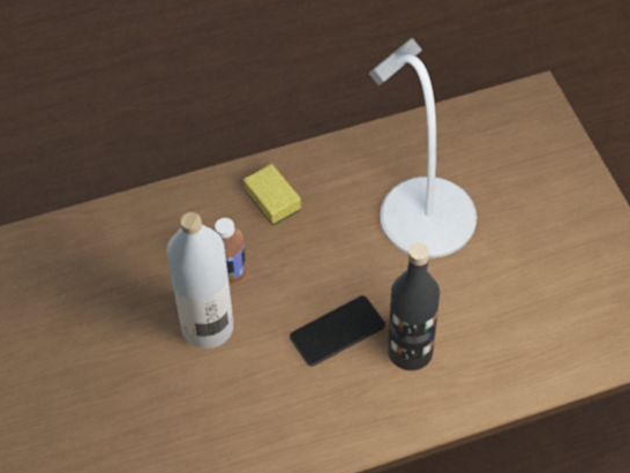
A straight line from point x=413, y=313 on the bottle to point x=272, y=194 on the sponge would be 0.43 m long.
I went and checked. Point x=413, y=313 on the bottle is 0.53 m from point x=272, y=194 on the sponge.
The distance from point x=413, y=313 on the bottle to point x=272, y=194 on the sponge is 0.53 m.
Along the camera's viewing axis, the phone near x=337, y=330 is 2.84 m out.
